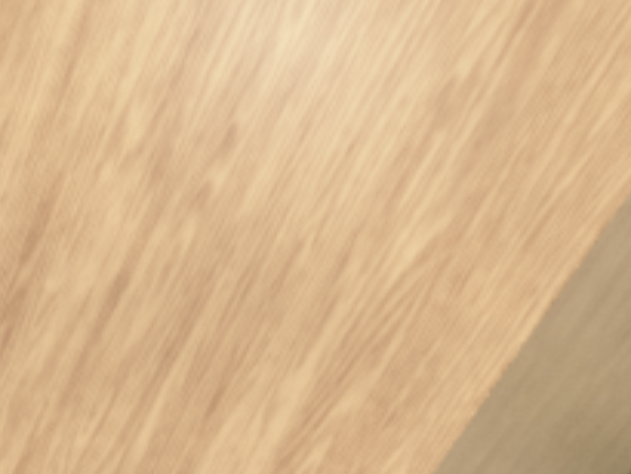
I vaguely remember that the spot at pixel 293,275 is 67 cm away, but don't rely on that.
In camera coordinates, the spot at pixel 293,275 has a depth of 43.7 cm.
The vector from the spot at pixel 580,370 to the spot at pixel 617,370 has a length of 7.5 cm.
